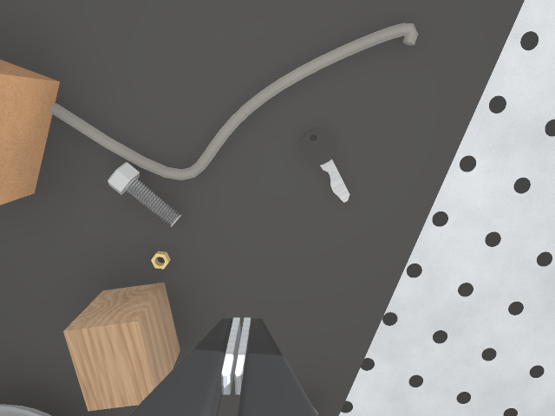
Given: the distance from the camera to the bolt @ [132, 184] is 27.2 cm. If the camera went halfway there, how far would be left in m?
Going by the figure you gave, it's 0.136 meters.
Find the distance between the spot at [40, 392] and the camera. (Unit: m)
That's 0.328 meters.
